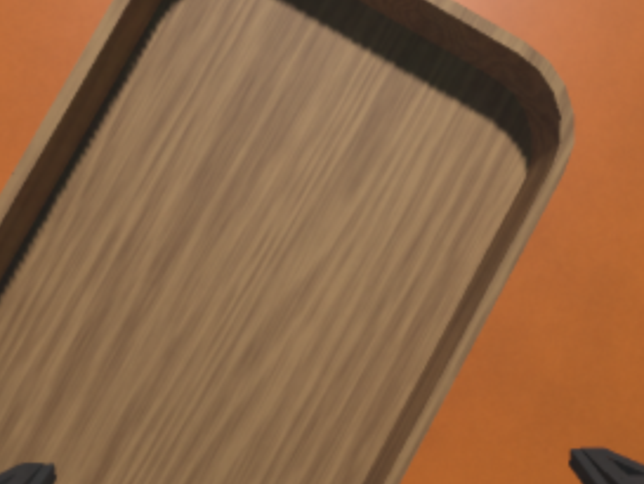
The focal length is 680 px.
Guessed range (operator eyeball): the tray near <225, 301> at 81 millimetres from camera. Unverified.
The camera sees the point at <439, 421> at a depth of 177 millimetres.
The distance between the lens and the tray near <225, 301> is 172 millimetres.
